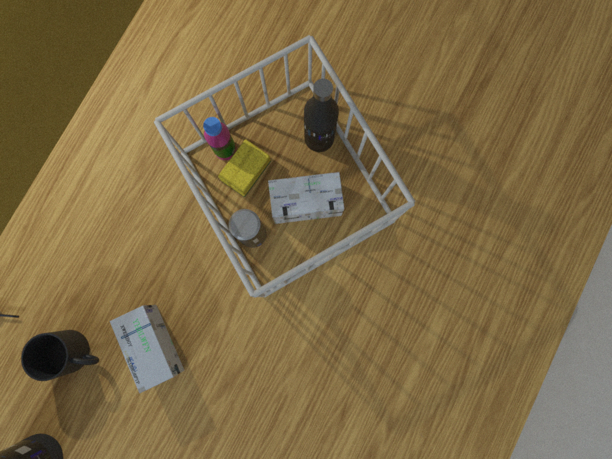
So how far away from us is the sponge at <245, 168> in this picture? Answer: approximately 913 millimetres
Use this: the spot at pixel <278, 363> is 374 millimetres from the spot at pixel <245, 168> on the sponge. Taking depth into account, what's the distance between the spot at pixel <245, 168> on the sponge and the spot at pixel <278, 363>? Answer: 374 millimetres
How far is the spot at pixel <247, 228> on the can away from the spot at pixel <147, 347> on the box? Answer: approximately 273 millimetres
